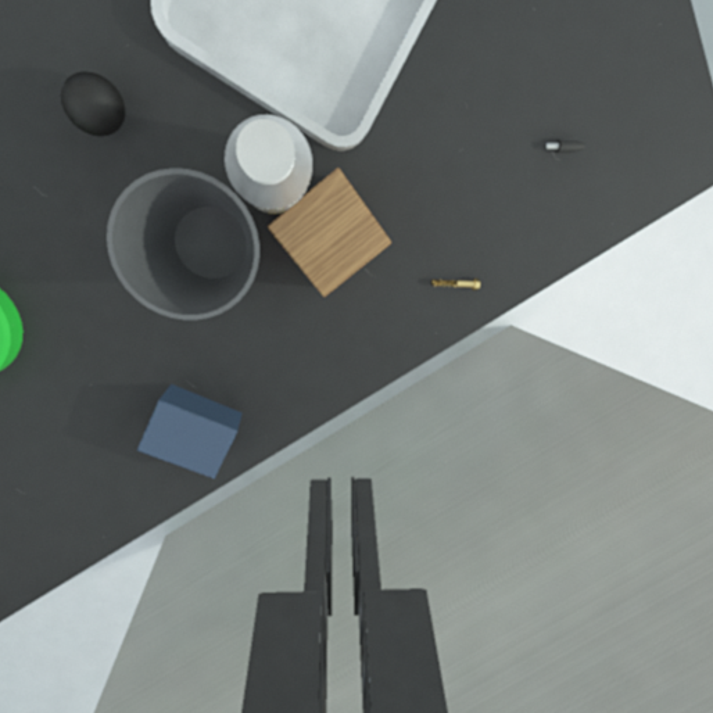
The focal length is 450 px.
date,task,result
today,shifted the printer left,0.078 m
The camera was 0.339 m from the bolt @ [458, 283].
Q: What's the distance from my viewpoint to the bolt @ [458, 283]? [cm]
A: 33.9
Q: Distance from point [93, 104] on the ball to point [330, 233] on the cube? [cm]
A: 15.1
